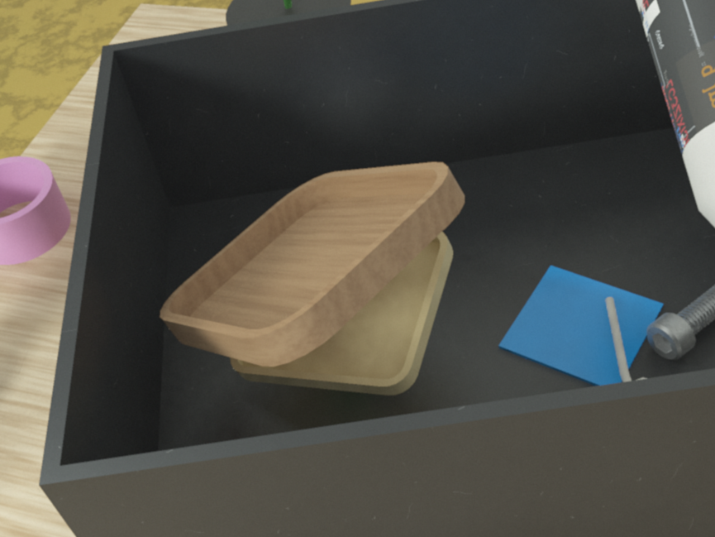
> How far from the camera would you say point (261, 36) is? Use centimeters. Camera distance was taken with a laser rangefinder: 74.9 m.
That 74.9 m doesn't fit this picture. I'd estimate 74.9 cm.
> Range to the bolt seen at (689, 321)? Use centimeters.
67.6 cm
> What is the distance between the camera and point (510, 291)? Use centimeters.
74.7 cm
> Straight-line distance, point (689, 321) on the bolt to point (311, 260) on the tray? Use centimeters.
27.5 cm
